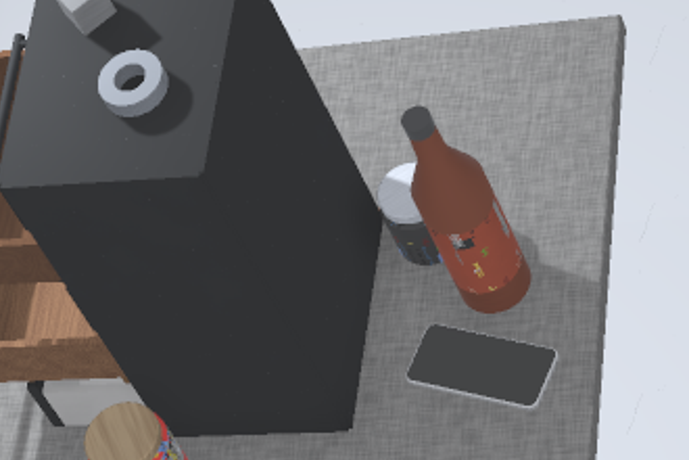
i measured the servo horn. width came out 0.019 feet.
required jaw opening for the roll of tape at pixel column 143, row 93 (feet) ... 0.2
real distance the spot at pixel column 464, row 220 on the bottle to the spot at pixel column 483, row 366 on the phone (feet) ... 0.6
